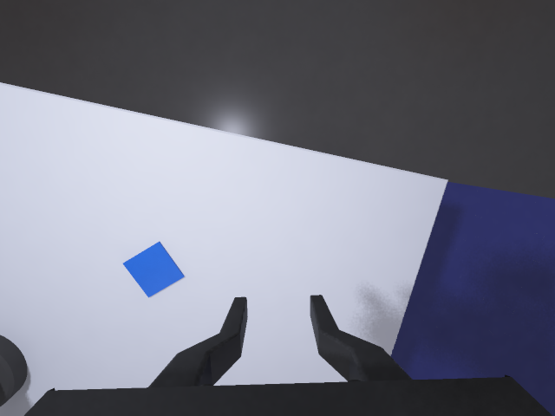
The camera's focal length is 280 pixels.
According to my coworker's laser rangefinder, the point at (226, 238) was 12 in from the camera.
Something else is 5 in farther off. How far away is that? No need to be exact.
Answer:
17 in
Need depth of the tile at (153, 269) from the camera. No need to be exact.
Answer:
About 12 in
